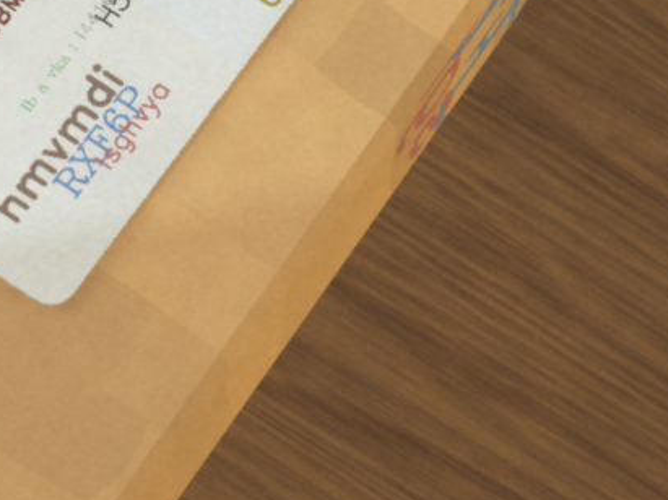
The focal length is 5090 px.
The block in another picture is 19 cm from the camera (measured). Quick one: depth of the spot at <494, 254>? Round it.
Roughly 134 cm.

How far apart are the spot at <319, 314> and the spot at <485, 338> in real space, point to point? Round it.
Roughly 4 cm.

